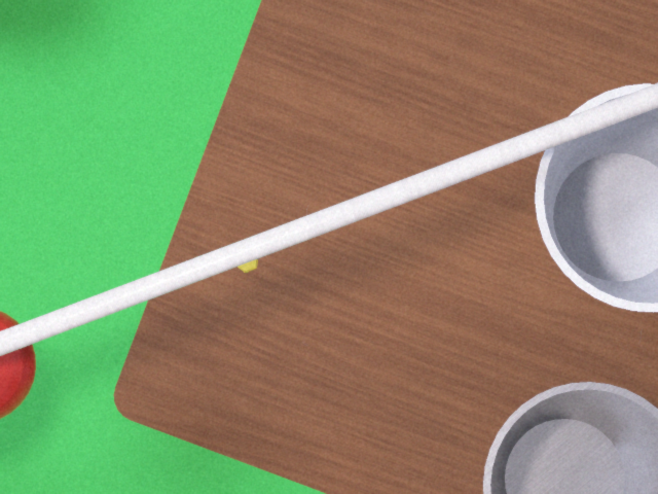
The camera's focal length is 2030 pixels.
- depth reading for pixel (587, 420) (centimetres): 88.4
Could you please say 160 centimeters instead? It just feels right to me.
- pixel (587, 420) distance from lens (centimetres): 88.4
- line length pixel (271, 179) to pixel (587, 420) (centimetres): 17.5
